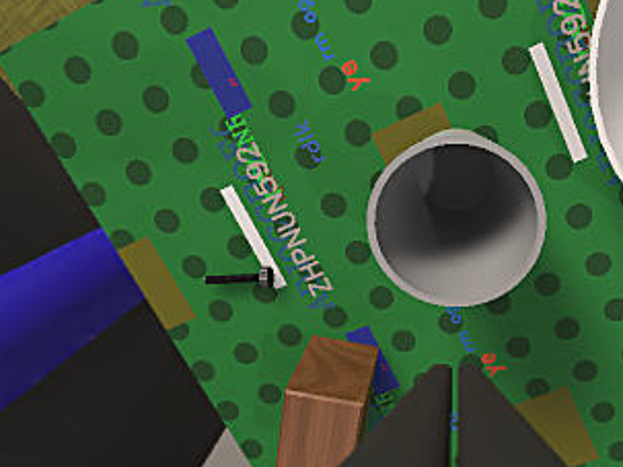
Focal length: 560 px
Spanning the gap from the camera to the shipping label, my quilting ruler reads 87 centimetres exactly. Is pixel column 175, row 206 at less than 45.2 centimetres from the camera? Yes.
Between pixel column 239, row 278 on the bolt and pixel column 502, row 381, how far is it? 16.4 centimetres
